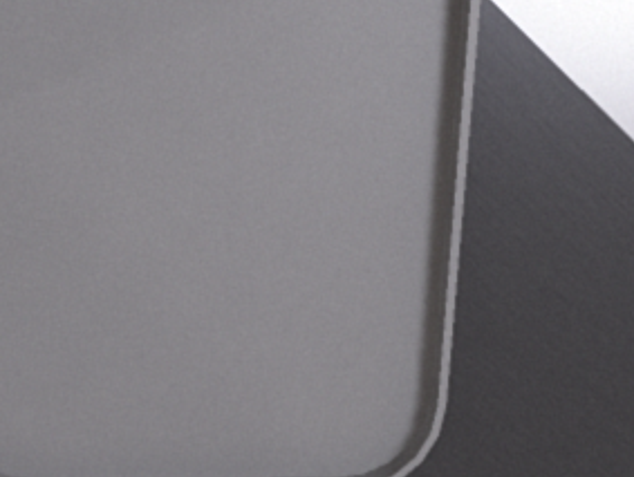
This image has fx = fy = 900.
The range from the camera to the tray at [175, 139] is 39cm.
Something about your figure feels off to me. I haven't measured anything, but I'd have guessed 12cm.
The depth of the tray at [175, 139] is 39cm.
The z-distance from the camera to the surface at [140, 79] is 38cm.
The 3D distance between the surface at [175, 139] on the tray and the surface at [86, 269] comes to 7cm.
